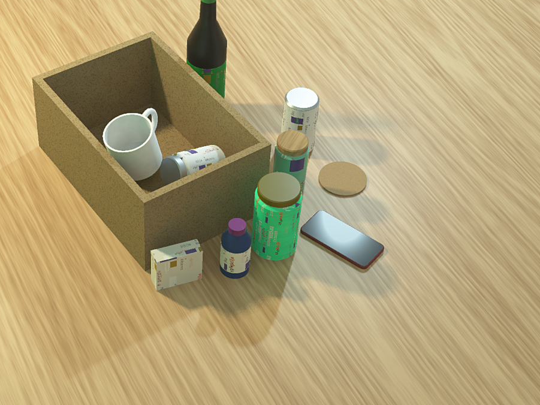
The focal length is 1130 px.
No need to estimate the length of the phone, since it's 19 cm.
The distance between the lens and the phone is 272 cm.
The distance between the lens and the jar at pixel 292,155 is 270 cm.
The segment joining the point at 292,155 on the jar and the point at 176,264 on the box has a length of 39 cm.
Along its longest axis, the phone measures 19 cm.
